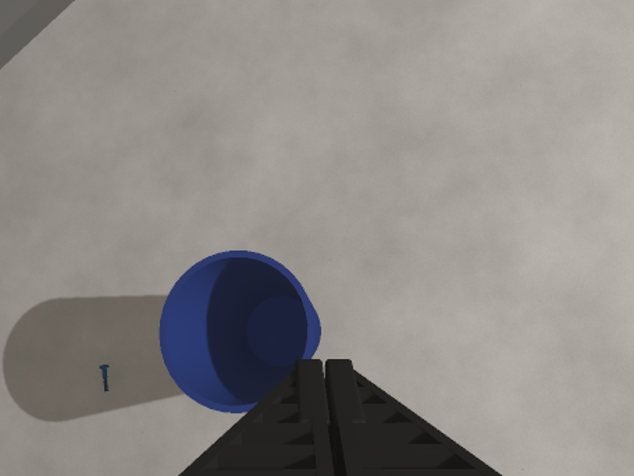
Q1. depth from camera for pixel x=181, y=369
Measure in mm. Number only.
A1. 242

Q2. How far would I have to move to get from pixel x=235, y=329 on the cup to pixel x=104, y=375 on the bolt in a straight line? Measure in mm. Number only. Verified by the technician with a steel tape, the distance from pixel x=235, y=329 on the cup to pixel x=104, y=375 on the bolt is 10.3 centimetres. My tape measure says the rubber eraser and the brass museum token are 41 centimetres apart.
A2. 103

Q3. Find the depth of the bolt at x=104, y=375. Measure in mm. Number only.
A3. 373

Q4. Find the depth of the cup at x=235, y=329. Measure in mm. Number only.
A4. 347

